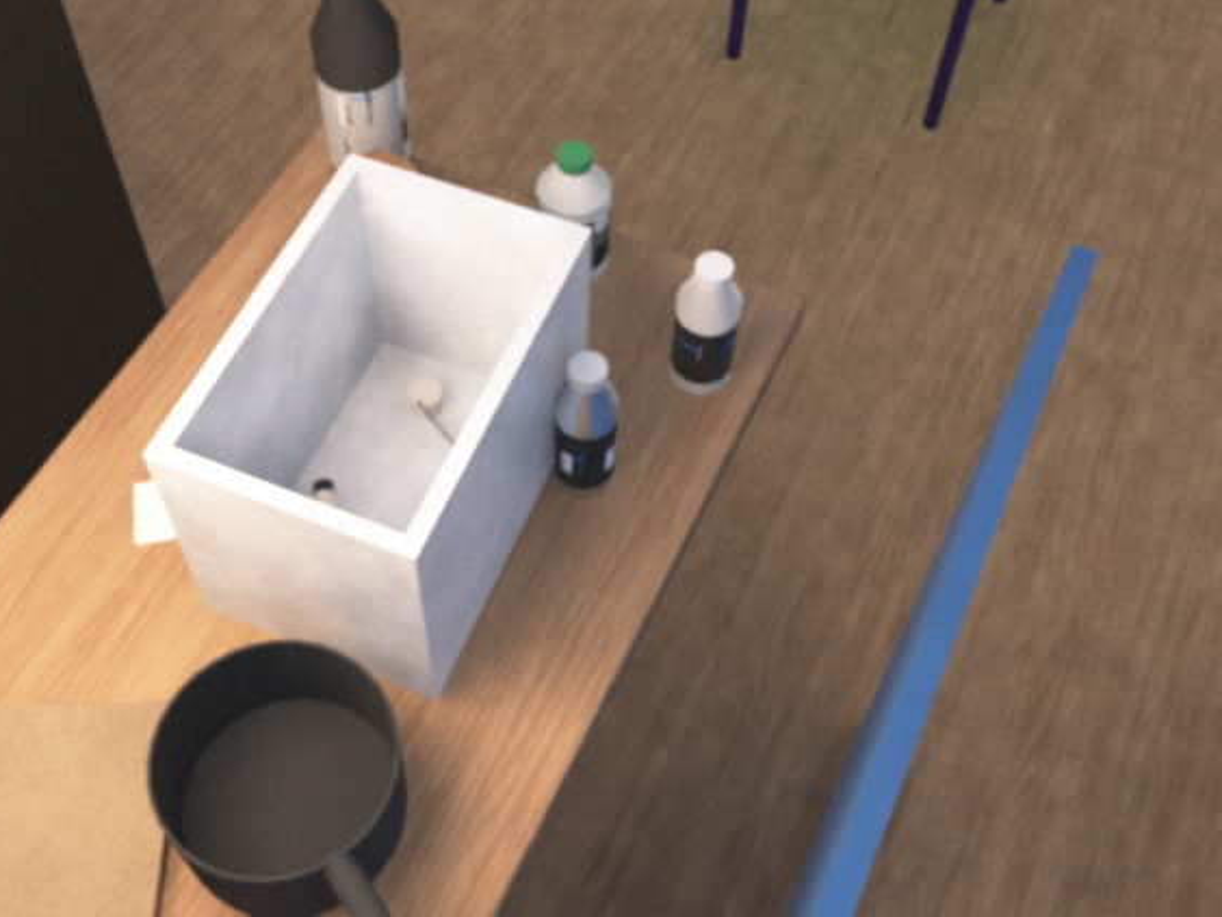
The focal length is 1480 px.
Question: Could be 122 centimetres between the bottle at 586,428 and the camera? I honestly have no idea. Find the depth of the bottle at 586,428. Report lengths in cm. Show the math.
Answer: Physical size ≈ 4.7 cm
Edges: (555, 424), (616, 424)
Size in the image = 616 − 555 = 61 px
Distance from the camera = focal length × physical size ÷ size in the image = 1480 × 4.7 ÷ 61 = 114.0 cm
